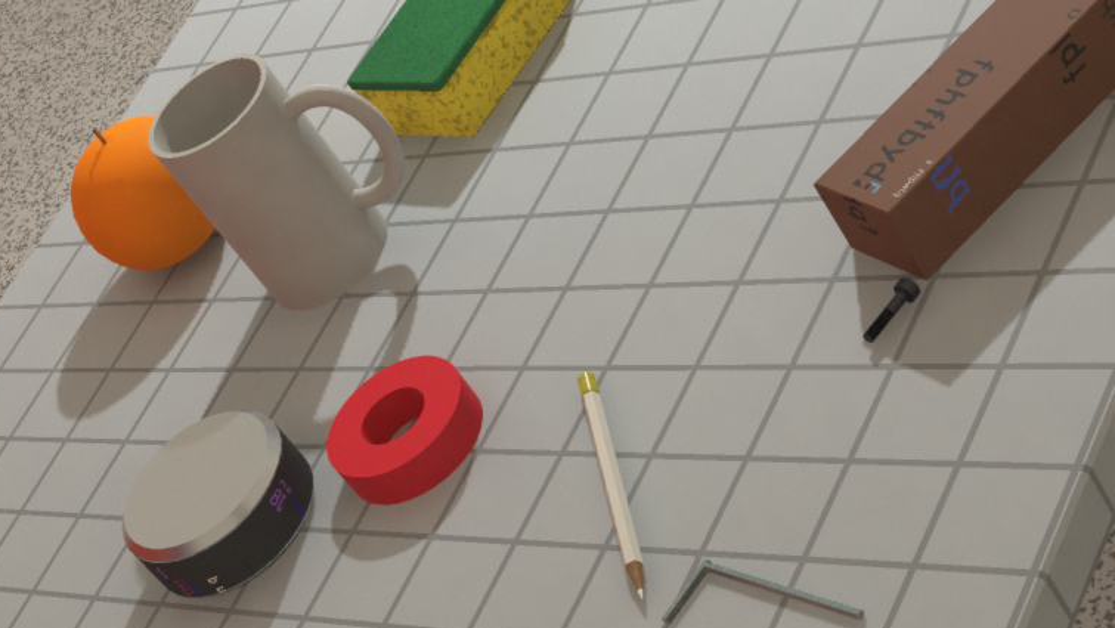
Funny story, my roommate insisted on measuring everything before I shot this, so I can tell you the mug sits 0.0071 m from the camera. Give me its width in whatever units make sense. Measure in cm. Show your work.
0.0071 m can't be right, so I'll go by the picture.
Depth ≈ 114.7 cm
Opposite edges: (211, 65), (374, 262)
Apparent span = √((374 − 211)² + (262 − 65)²) = 256 px
Focal length ≈ 2420 px
Real span = depth × apparent span ÷ focal length = 114.7 × 256 ÷ 2420 = 12.1 cm
